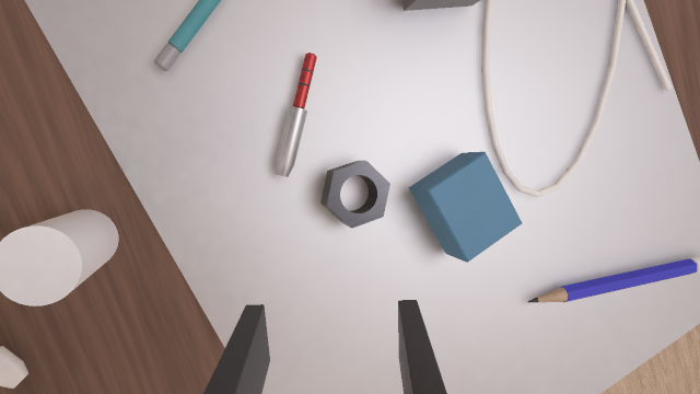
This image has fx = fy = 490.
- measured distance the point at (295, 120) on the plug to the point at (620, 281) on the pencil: 23.1 centimetres
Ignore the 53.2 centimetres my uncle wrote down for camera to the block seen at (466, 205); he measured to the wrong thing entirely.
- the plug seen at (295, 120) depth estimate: 25.5 centimetres
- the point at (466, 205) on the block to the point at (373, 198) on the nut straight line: 5 centimetres
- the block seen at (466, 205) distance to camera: 26.3 centimetres
